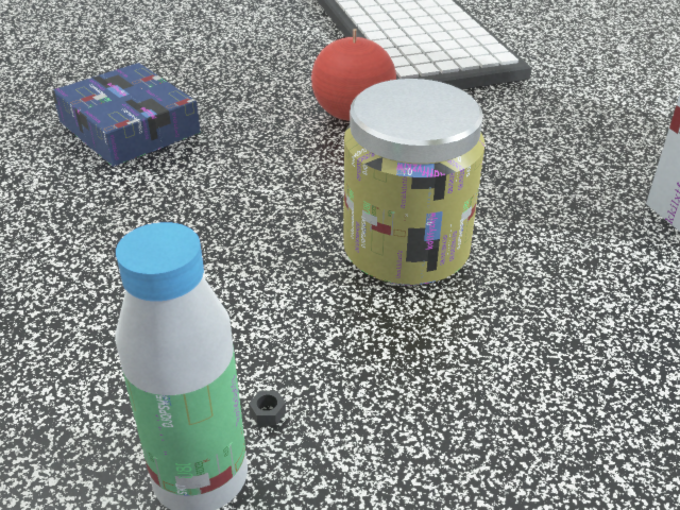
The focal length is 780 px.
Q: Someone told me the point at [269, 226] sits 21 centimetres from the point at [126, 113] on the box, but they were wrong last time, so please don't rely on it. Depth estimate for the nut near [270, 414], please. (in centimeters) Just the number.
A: 39.2
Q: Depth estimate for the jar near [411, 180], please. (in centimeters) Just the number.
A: 42.4
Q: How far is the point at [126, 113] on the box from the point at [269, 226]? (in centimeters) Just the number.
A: 15.1
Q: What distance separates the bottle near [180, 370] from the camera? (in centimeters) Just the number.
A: 29.9
